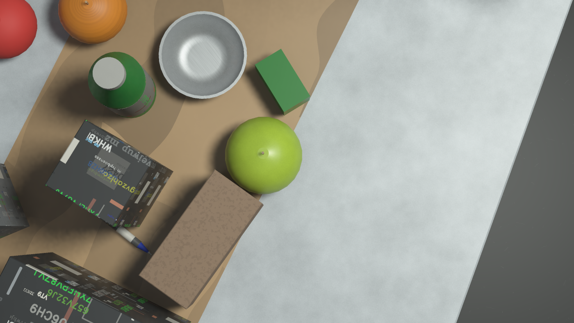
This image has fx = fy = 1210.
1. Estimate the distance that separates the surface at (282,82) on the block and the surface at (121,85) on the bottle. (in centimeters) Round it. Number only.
19
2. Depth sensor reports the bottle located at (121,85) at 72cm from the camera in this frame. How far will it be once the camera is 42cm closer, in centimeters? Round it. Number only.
30
